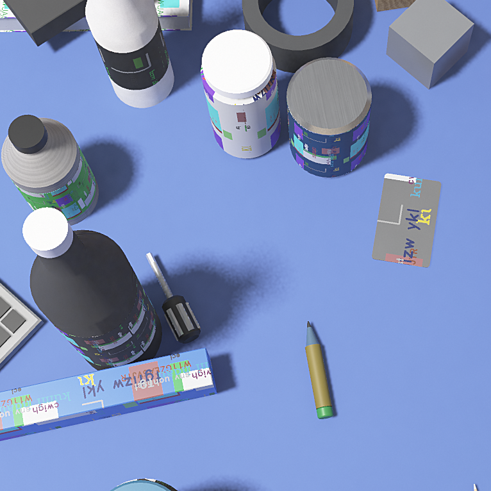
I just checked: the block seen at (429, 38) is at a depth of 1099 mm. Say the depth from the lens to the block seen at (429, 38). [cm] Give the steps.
Depth ≈ 109.9 cm (from the question)
Answer: 109.9 cm
